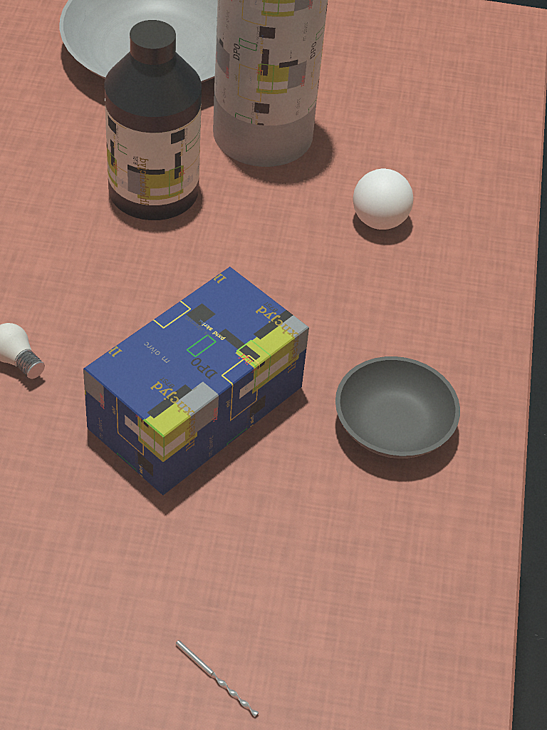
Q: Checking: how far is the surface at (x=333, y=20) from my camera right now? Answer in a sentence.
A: The camera sees the surface at (x=333, y=20) at a depth of 46 in.
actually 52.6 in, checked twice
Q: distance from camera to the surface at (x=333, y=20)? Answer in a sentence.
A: The camera sees the surface at (x=333, y=20) at a depth of 52.6 in.
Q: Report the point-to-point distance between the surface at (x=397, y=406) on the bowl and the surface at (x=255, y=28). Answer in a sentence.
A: Measured point to point, the surface at (x=397, y=406) on the bowl and the surface at (x=255, y=28) are 12.3 in apart.
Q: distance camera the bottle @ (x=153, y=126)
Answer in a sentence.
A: Measured from the camera, the bottle @ (x=153, y=126) is 42.4 in away.
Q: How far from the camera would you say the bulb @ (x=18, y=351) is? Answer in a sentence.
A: The camera is separated from the bulb @ (x=18, y=351) by 40.6 in.
